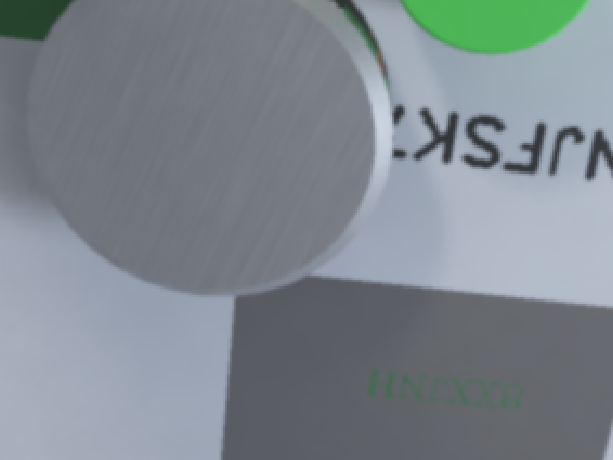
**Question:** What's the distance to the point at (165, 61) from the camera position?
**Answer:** 20.9cm

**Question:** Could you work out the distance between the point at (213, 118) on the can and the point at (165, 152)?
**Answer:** 1.4cm

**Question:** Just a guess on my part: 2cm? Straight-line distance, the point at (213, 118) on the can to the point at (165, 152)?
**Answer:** 1.4cm

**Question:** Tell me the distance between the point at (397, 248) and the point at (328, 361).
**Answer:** 4.2cm

